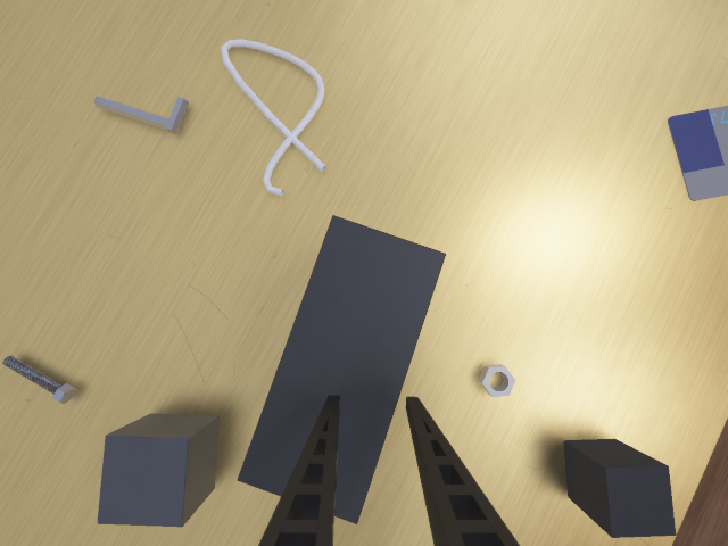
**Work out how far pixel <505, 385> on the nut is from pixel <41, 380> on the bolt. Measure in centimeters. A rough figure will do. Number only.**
26

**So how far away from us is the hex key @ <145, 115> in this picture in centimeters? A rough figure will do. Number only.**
23

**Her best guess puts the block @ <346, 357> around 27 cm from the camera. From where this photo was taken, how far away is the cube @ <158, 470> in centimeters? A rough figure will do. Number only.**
18

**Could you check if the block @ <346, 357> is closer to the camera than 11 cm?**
no

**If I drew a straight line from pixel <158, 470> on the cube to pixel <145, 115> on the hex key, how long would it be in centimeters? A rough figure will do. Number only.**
20

